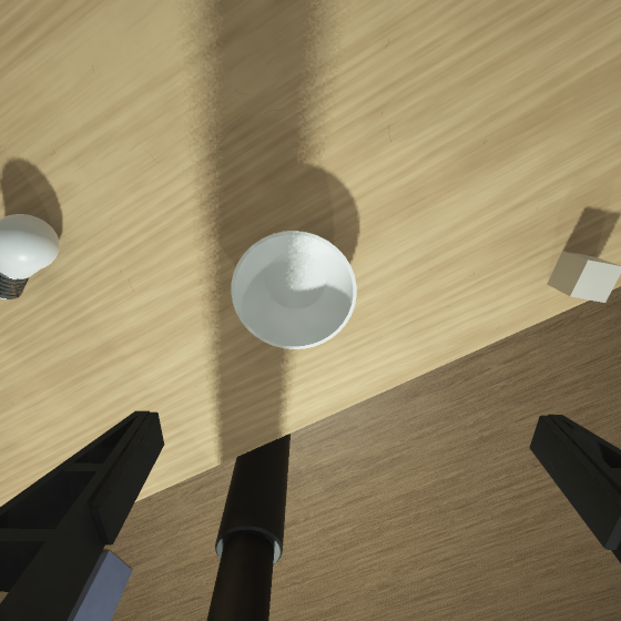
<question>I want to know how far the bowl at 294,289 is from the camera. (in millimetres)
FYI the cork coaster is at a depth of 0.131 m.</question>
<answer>about 350 mm</answer>
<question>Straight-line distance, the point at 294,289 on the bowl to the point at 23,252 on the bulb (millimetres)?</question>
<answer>about 228 mm</answer>
